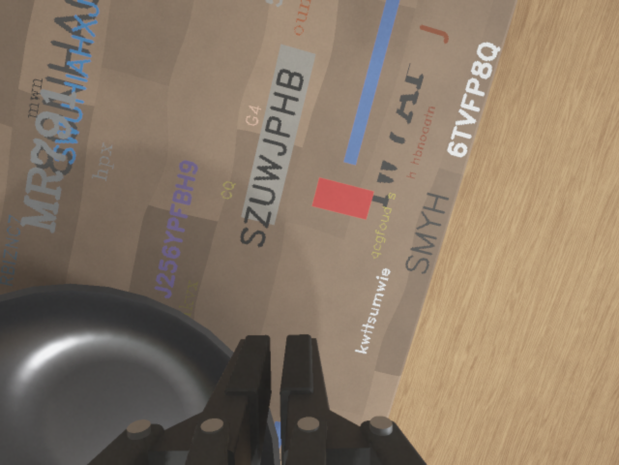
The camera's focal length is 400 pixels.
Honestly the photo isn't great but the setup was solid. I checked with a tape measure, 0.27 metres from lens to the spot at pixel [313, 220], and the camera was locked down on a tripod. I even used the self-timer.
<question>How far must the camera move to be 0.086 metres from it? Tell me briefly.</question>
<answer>Going by the figure you gave, it's 0.184 metres.</answer>
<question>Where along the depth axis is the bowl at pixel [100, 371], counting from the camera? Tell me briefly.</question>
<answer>That's 0.274 metres.</answer>
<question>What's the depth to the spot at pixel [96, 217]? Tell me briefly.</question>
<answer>The camera is 0.261 metres from the spot at pixel [96, 217].</answer>
